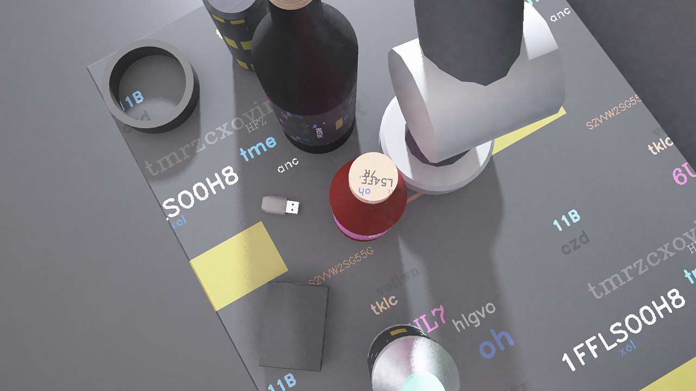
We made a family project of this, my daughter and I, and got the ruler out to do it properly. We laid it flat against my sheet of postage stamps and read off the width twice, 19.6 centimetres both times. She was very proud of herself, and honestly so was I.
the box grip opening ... 5.8 centimetres
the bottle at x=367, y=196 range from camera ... 35.3 centimetres
